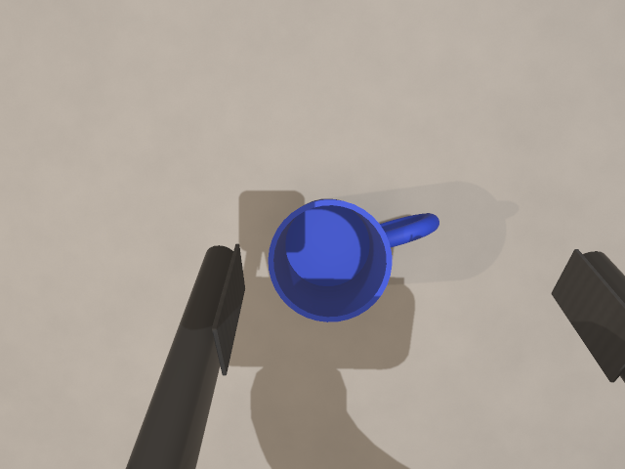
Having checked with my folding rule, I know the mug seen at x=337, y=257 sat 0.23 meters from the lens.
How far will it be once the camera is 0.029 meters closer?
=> 0.201 meters
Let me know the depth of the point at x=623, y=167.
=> 0.225 meters
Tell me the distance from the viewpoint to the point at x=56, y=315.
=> 0.241 meters
